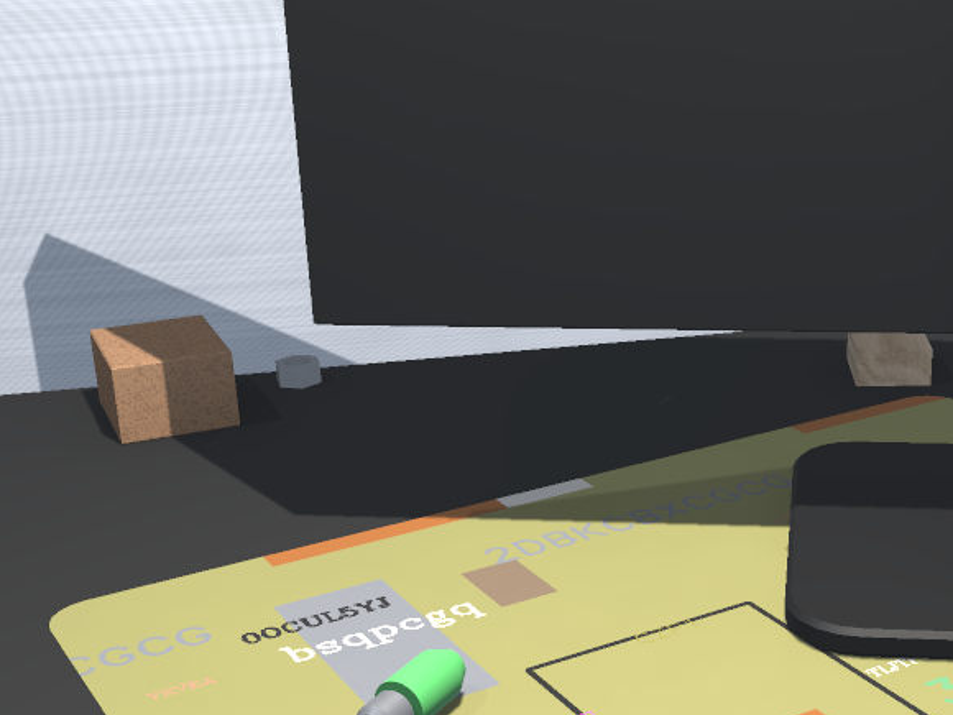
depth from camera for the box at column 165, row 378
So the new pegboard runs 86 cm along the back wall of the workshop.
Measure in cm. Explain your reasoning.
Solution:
Actual span ≈ 5.8 cm
Edges: (99, 388), (232, 369)
Span in the image = √((232 − 99)² + (388 − 369)²) = 134 px
Focal length ≈ 1690 px
Depth = focal length × actual span ÷ span in the image = 1690 × 5.8 ÷ 134 = 73.1 cm
